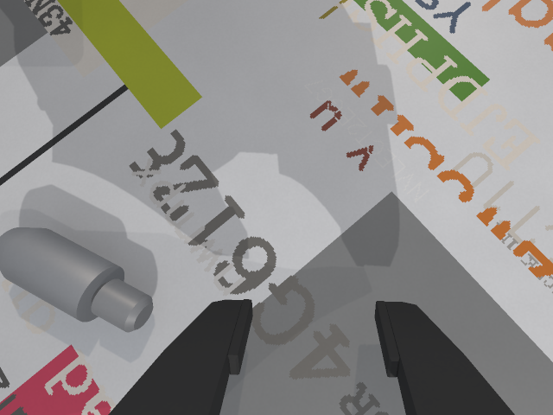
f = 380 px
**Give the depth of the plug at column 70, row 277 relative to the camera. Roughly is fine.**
10 cm.

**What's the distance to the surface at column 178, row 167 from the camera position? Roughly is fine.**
13 cm.

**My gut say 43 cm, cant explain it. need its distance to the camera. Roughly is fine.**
13 cm.

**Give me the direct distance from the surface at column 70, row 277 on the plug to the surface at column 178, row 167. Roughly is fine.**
4 cm.

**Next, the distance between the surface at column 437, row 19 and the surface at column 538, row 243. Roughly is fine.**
8 cm.

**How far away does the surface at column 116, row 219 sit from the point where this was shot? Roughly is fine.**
12 cm.

